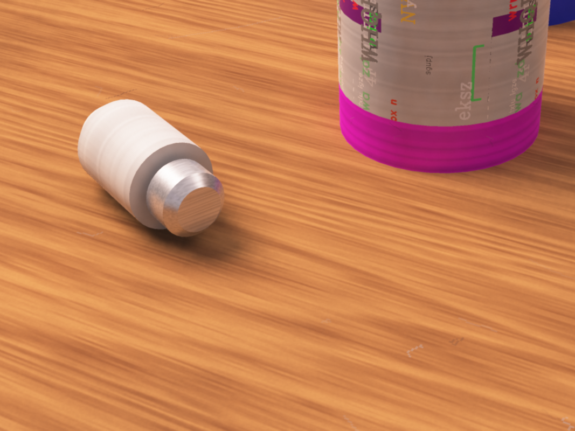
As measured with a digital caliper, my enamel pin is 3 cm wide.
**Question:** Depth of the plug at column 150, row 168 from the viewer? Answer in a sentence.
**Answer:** The camera sees the plug at column 150, row 168 at a depth of 30.5 cm.

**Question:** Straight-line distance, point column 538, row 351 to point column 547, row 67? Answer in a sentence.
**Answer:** In the real scene, point column 538, row 351 and point column 547, row 67 are separated by 14.5 cm, point to point.

